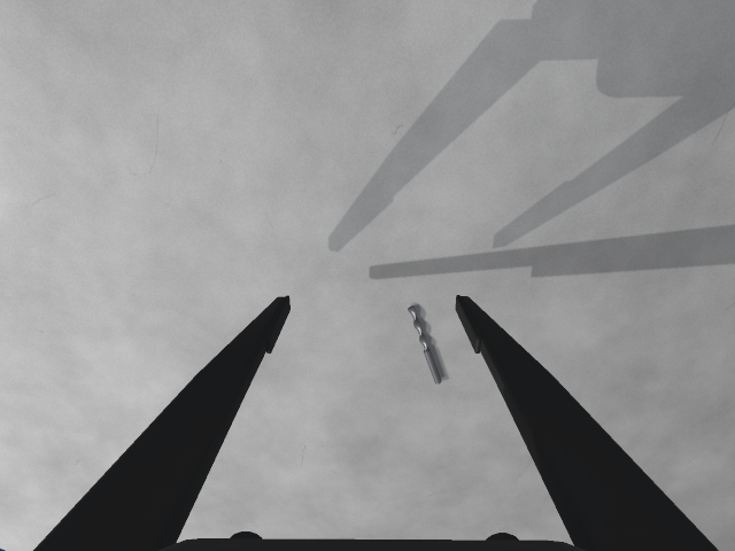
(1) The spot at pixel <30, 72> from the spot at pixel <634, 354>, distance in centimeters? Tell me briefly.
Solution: The distance is about 32.8 centimeters.
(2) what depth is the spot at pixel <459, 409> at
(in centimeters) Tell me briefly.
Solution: It's about 22.5 centimeters away.
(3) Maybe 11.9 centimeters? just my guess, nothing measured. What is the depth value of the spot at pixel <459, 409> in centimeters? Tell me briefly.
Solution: 22.5 centimeters or so.
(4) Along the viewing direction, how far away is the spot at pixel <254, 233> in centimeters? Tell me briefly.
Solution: 18.2 centimeters from the camera.
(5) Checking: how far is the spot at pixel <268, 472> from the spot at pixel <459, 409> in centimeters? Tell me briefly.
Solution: My estimate is 13.3 centimeters.
